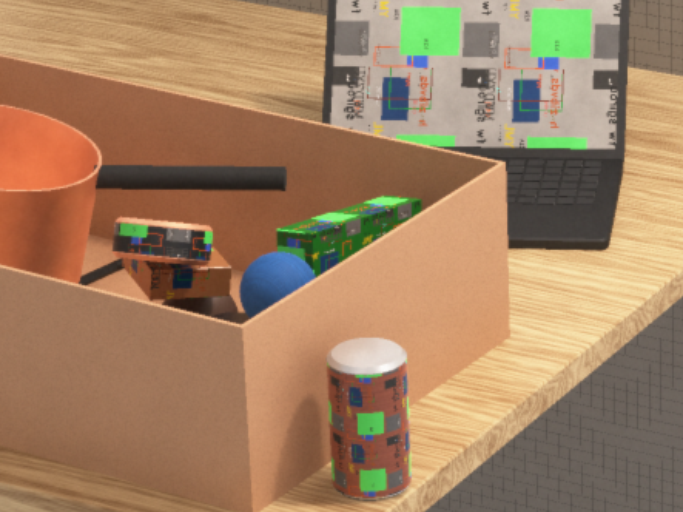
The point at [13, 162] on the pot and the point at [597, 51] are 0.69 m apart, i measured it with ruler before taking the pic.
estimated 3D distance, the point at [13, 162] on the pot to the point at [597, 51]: 0.69 m
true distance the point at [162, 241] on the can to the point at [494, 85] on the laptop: 0.71 m
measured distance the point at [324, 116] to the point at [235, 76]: 0.29 m
